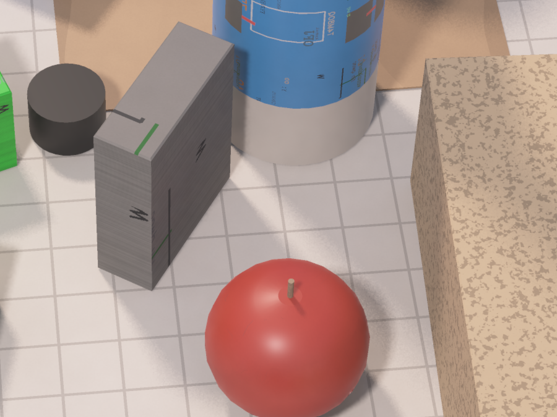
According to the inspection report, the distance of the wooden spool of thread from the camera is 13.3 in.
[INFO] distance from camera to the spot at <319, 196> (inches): 44.1
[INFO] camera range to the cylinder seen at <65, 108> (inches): 43.8
